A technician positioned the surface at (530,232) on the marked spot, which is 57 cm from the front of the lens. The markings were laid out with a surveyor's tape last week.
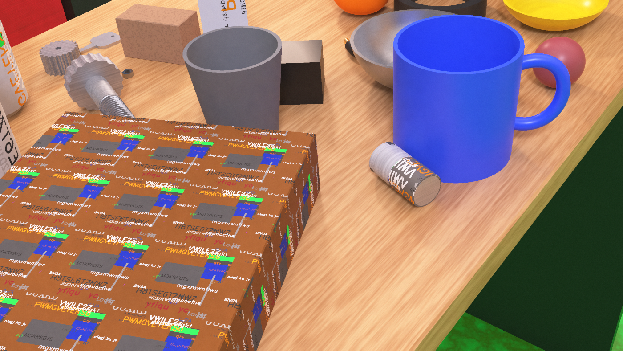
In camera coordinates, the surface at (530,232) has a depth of 57 cm.
